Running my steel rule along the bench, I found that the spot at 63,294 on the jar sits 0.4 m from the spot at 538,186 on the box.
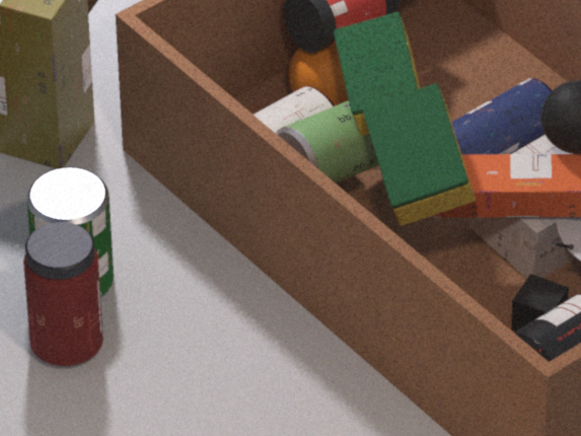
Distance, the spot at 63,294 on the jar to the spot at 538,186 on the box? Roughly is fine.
0.4 m

